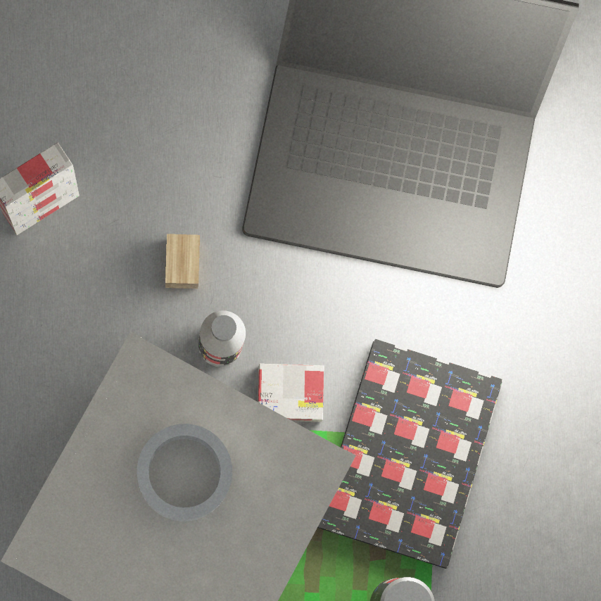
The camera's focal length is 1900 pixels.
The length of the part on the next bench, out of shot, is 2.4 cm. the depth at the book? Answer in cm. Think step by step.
Actual span: about 24.9 cm
Opposite edges: (381, 547), (439, 359)
Apparent span = sqrt((439 - 381)^2 + (547 - 359)^2) = 197 px
Depth = focal length * actual span / apparent span = 1900 * 24.9 / 197 = 240.2 cm
